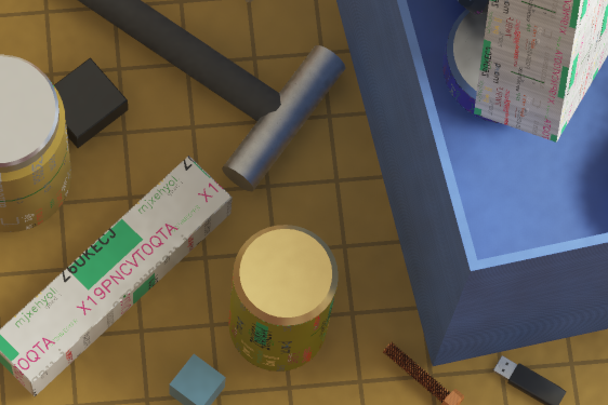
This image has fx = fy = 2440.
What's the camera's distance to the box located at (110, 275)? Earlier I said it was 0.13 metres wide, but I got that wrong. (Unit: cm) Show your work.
Actual span: about 4.8 cm
Opposite edges: (87, 250), (135, 301)
Span in pixels = sqrt((135 - 87)^2 + (301 - 250)^2) = 70 px
Distance from the camera = focal length * actual span / span in pixels = 2440 * 4.8 / 70 = 167.3 cm
